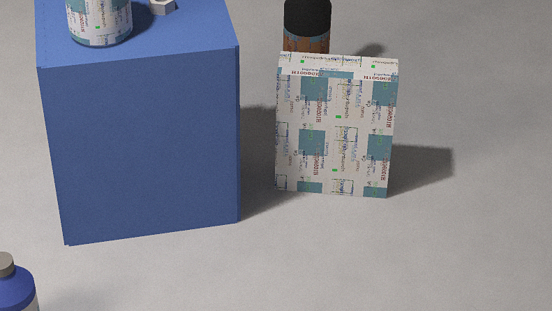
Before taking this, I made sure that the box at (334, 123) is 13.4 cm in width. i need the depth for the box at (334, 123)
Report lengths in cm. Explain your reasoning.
Real size = 13.4 cm (from the question)
Endpoints: (275, 120), (393, 128)
Apparent size = sqrt((393 - 275)**2 + (128 - 120)**2) = 118 px
Focal length ~ 980 px
Depth = focal length * real size / apparent size = 980 * 13.4 / 118 = 111.3 cm
